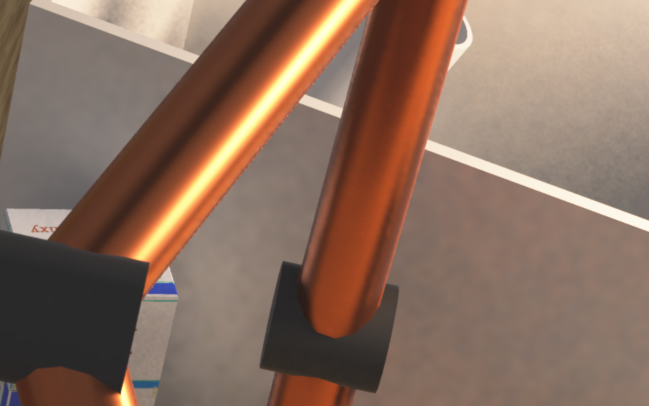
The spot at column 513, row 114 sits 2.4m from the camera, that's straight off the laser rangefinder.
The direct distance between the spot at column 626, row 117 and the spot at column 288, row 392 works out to 0.41m.
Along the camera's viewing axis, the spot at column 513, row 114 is 2.4m out.
